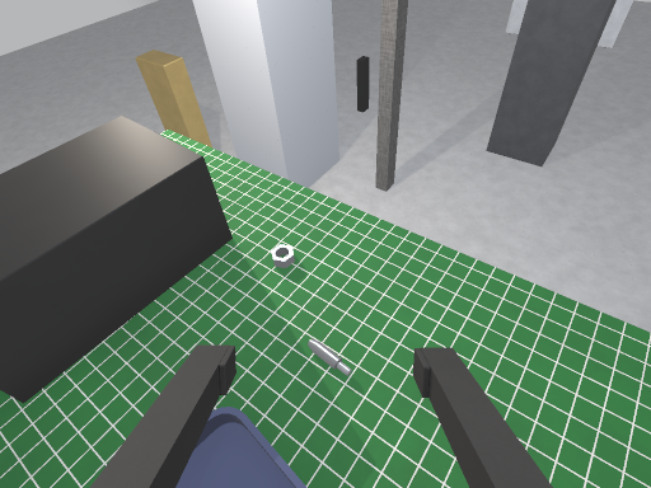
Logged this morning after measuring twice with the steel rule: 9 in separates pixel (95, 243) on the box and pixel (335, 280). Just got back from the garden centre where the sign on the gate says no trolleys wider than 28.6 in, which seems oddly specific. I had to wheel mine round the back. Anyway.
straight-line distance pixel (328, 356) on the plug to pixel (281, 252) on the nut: 5.7 in
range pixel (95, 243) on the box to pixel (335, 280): 9 in
